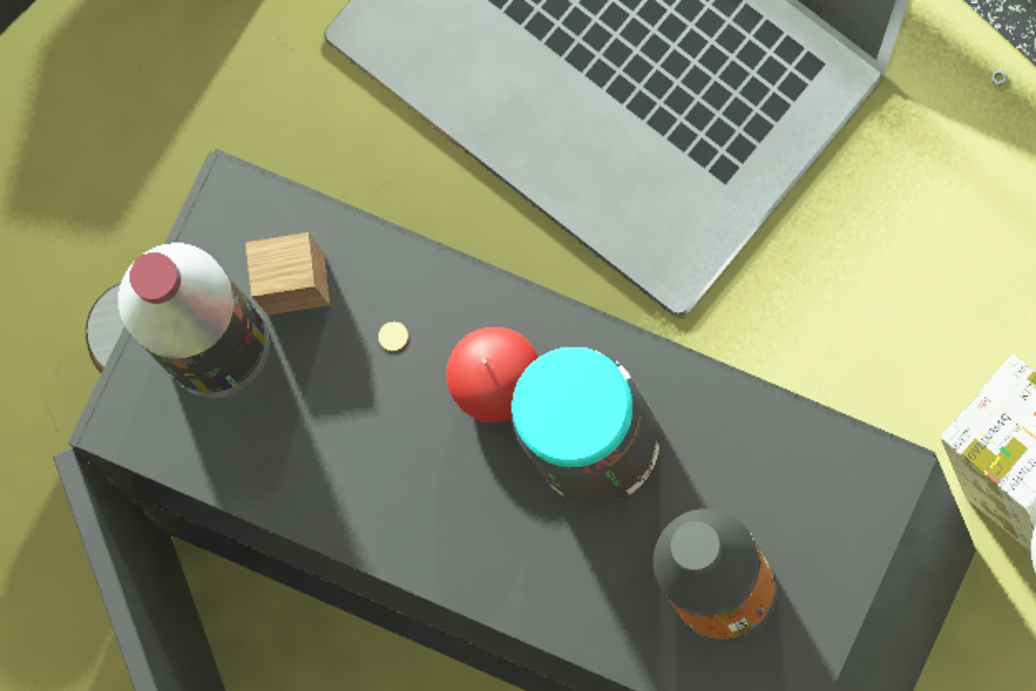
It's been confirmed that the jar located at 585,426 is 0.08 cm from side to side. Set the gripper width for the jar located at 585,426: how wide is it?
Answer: It looks closer to 0.08 meters, so I'd double-check that 0.08 cm.
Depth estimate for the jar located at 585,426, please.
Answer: ~3.56 meters
